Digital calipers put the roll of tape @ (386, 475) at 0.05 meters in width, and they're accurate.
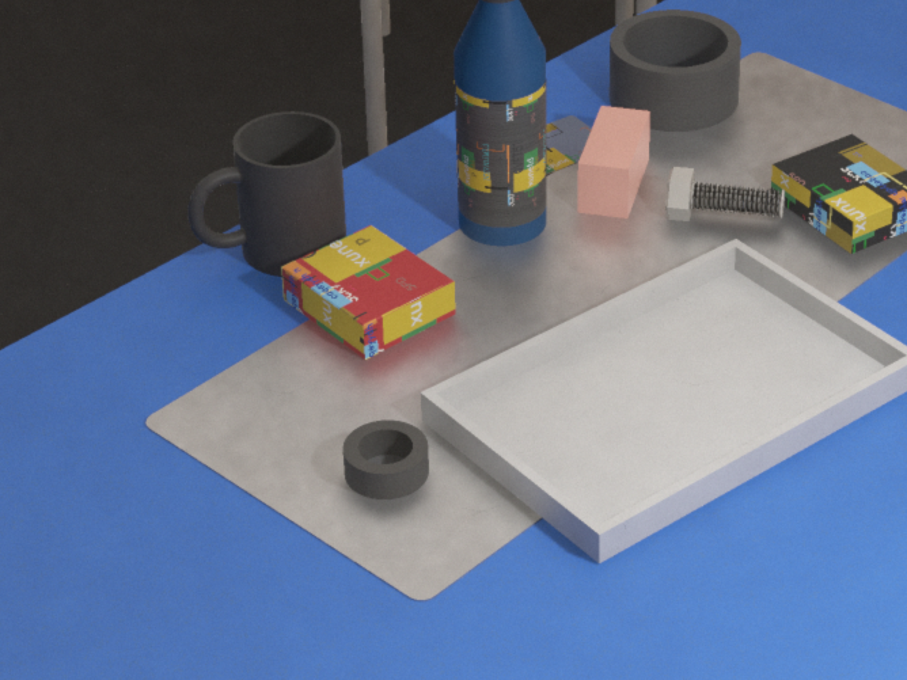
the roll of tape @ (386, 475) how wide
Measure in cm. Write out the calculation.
Actual span ~ 5.0 cm, as given
Answer: 5.0 cm
